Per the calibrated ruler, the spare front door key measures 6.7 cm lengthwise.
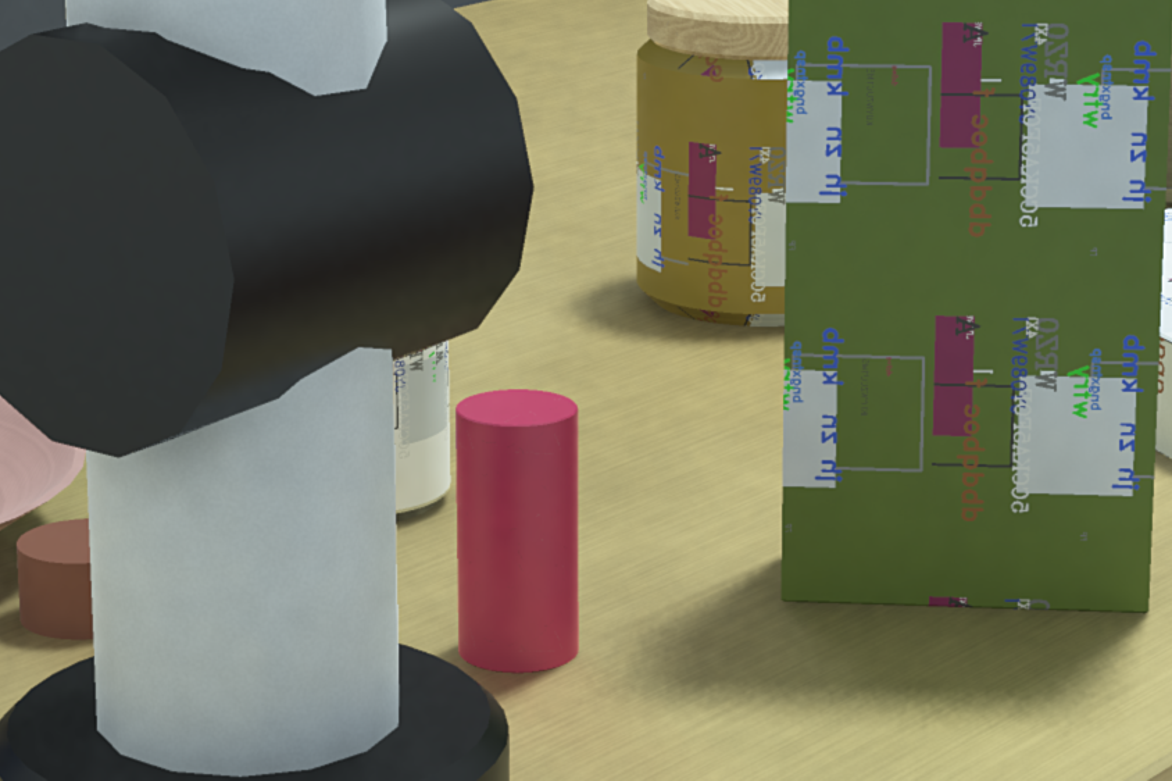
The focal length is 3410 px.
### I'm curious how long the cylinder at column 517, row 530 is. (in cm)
7.1

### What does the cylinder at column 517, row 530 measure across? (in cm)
3

